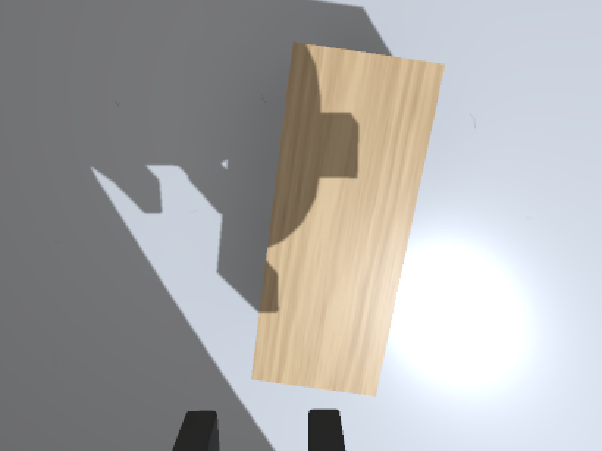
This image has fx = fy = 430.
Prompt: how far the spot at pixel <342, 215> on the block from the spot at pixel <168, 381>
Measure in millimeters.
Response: 108 mm.

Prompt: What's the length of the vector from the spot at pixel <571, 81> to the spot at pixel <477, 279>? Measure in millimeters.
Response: 73 mm.

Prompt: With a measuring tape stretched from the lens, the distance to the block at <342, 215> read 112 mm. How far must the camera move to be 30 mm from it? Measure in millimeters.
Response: 82 mm.

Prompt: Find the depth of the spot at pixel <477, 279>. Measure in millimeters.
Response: 158 mm.

